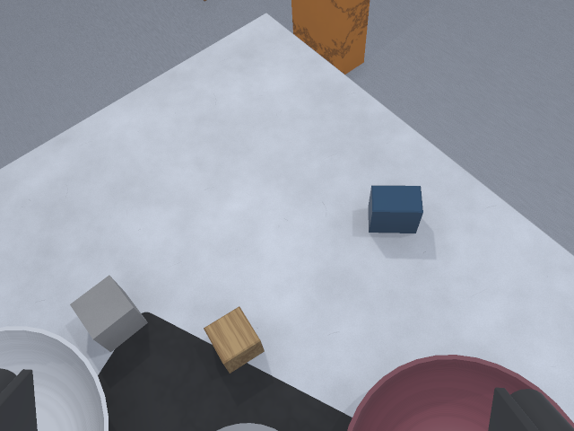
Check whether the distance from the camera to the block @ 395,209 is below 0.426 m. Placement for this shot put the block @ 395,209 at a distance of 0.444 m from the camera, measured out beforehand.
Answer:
No.
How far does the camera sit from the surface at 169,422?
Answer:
0.403 m.
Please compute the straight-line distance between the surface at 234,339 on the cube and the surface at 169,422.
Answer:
0.088 m.
